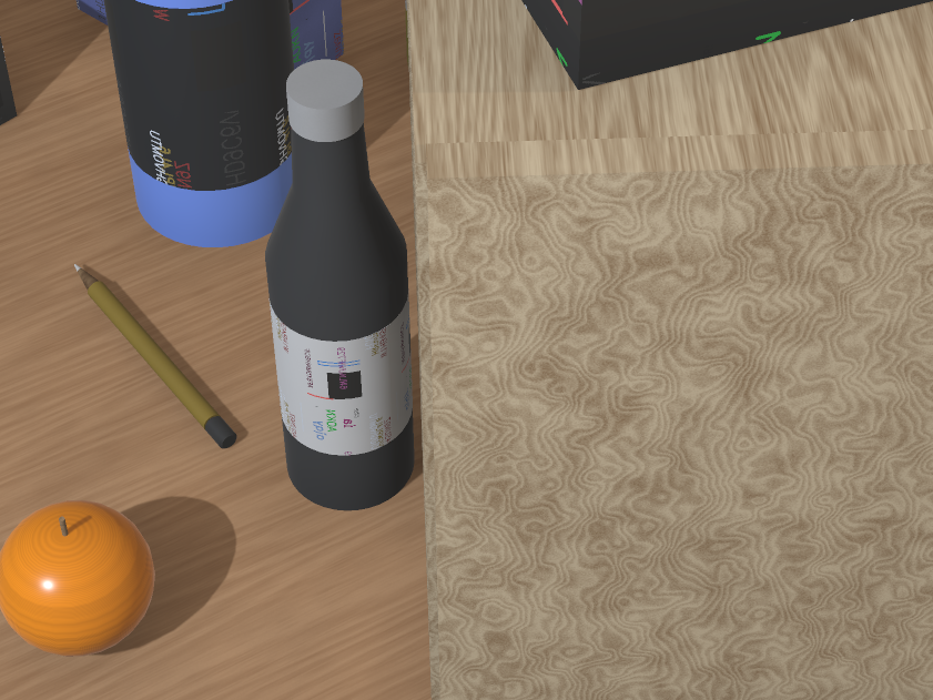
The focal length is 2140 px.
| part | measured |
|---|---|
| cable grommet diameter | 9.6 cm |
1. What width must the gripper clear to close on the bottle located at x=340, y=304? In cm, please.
6 cm or so.
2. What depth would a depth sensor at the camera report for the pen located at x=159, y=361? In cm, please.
It's 104 cm away.
